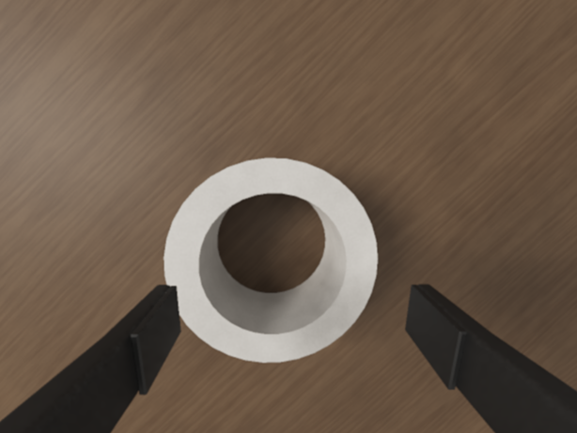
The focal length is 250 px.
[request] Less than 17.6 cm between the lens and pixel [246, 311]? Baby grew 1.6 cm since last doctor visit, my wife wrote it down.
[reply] yes
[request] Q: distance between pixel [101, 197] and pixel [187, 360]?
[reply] about 13 cm
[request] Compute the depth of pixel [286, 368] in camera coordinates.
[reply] about 19.3 cm
